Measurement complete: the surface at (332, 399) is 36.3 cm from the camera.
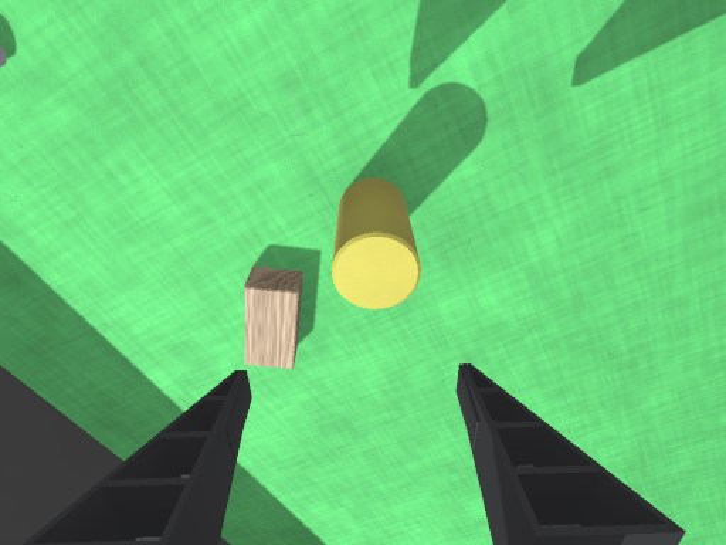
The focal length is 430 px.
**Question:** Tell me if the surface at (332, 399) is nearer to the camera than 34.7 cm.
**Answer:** no

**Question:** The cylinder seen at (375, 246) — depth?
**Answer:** 19.8 cm.

